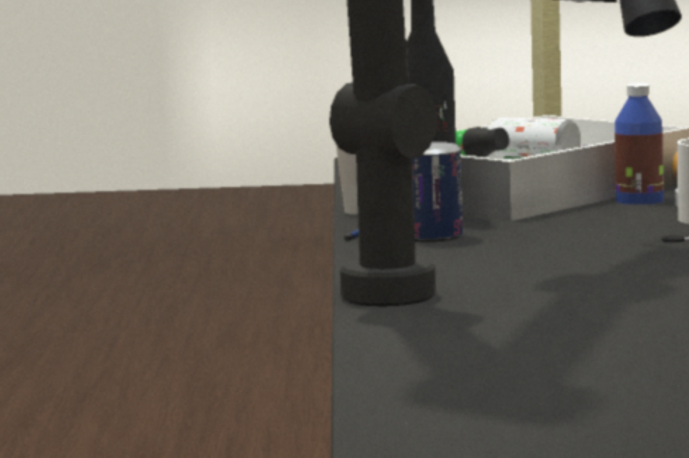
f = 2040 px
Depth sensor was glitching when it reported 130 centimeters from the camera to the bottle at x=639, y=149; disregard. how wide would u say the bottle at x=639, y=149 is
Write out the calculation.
Distance from the camera ≈ 263.9 cm
Edge pixels: (615, 144), (661, 144)
Size in pixels = 661 - 615 = 46 px
Physical size = distance from the camera × size in pixels / focal length = 263.9 × 46 / 2040 = 6.0 cm
